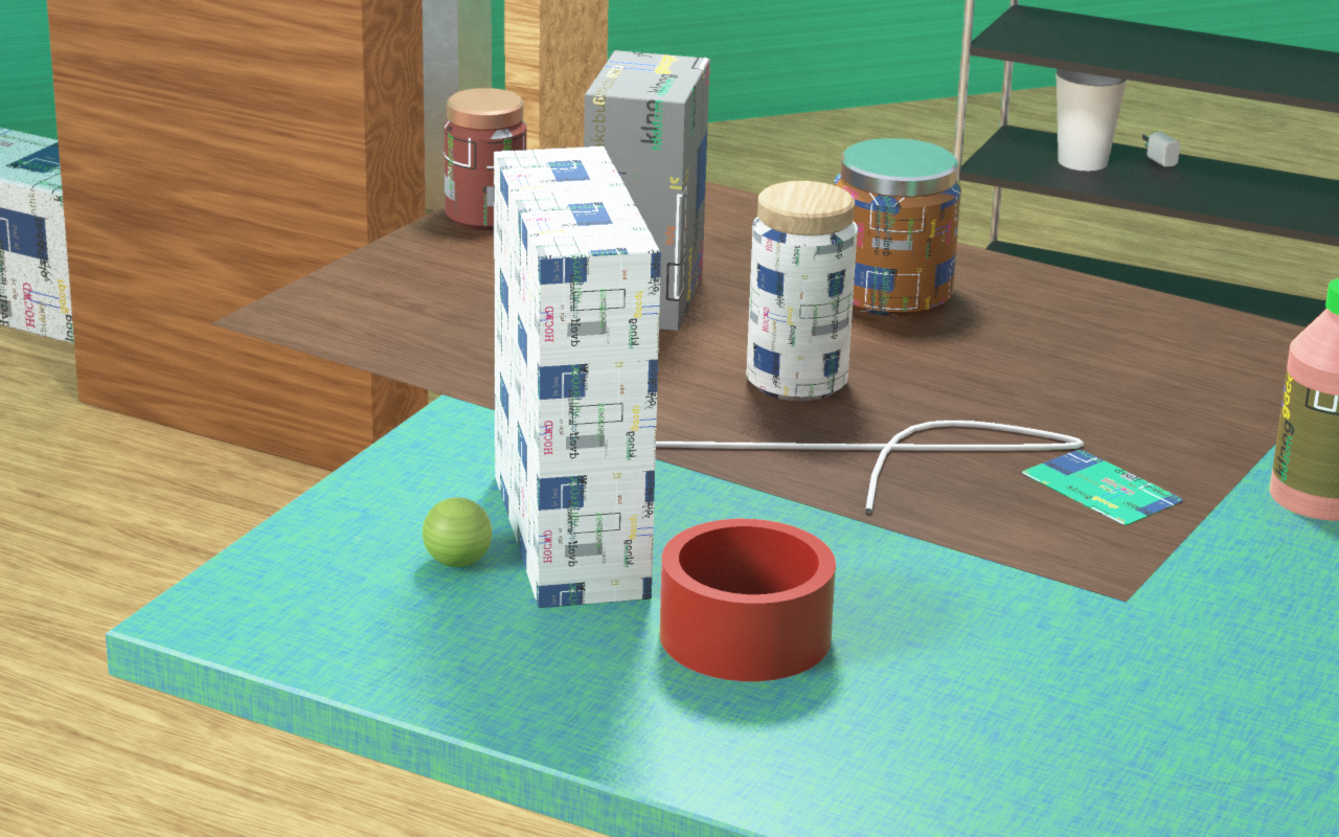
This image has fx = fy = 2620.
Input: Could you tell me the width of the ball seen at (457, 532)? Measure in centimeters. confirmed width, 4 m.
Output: It looks closer to 4 cm, so I'd double-check that 4 m.
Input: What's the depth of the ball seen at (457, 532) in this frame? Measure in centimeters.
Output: 148 cm
